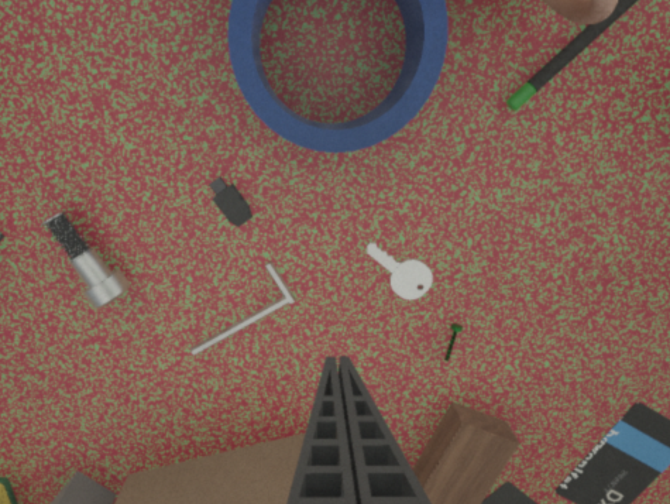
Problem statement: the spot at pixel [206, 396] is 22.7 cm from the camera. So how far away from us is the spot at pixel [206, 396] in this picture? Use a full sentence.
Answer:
The camera is separated from the spot at pixel [206, 396] by 22.7 cm.
